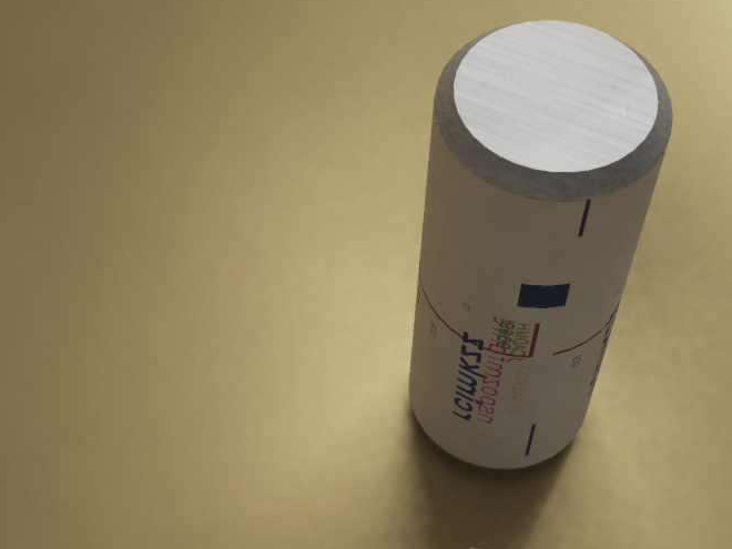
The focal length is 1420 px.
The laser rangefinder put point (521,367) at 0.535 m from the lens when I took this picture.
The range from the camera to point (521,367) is 0.535 m.
